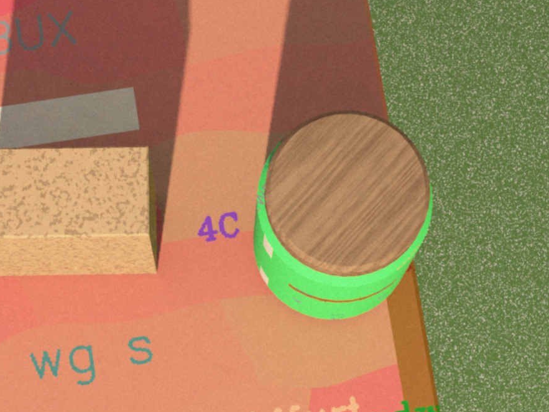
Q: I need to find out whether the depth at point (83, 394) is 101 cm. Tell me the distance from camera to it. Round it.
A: Around 84 cm.
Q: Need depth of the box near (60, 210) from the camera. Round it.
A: Around 77 cm.
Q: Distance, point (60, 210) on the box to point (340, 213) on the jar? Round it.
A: Around 11 cm.
